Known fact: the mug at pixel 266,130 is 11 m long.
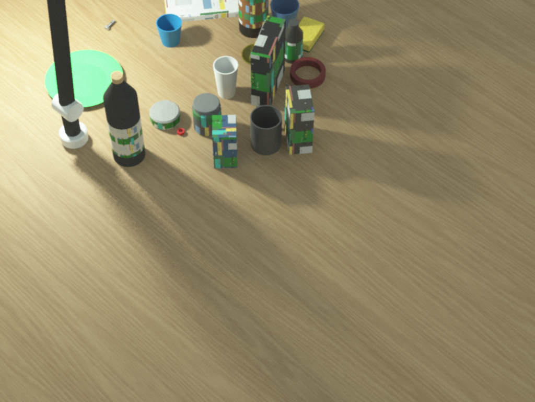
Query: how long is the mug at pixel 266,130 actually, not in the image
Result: That 11 m doesn't fit this picture. I'd estimate 0.13 m.
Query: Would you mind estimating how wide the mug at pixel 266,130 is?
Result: 0.08 m
